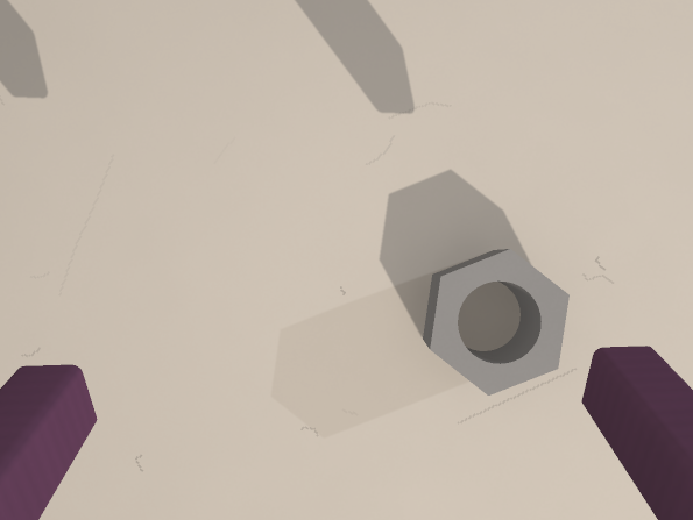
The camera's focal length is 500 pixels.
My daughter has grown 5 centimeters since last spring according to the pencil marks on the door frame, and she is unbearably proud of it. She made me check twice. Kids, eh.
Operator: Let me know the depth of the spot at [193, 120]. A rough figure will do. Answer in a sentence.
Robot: In camera coordinates, the spot at [193, 120] has a depth of 14 centimeters.
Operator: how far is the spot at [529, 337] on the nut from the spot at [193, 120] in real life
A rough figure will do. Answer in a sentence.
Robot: The distance from the spot at [529, 337] on the nut to the spot at [193, 120] is 11 centimeters.
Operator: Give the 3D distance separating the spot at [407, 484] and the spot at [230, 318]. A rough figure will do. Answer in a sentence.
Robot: The segment joining the spot at [407, 484] and the spot at [230, 318] has a length of 7 centimeters.
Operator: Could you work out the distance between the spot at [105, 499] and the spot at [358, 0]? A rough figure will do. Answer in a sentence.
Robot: Between the spot at [105, 499] and the spot at [358, 0], the distance is 16 centimeters.
